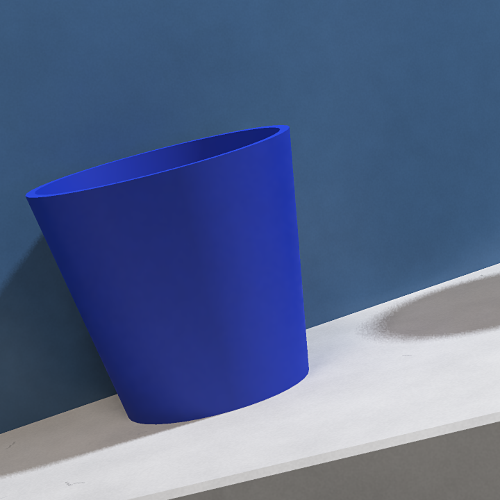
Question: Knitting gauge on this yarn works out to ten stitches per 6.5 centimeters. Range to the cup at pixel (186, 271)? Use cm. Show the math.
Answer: True size: about 7.1 cm
Edges: (79, 310), (299, 252)
Size in the image = sqrt((299 - 79)^2 + (310 - 252)^2) = 228 px
Focal length: about 1720 px
Depth = focal length * true size / size in the image = 1720 * 7.1 / 228 = 53.6 cm
